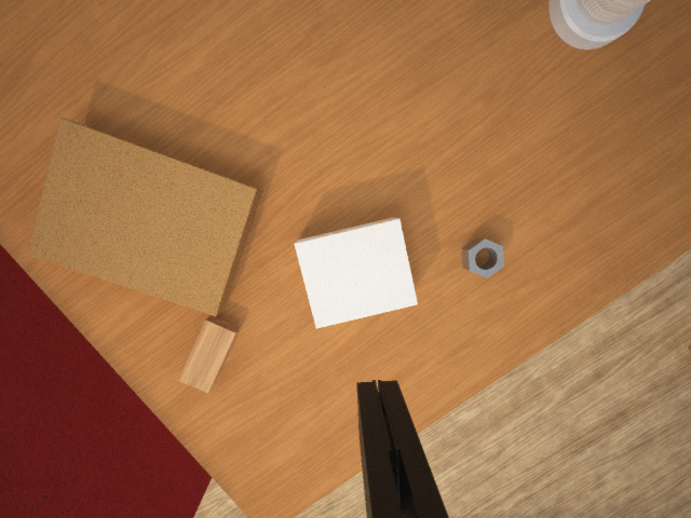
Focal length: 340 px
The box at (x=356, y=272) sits 0.344 metres from the camera.
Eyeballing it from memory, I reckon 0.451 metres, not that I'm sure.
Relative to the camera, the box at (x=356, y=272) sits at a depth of 0.344 metres.
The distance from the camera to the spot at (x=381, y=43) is 0.351 metres.
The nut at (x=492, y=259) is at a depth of 0.378 metres.
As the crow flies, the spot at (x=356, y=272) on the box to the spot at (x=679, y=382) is 1.855 metres.
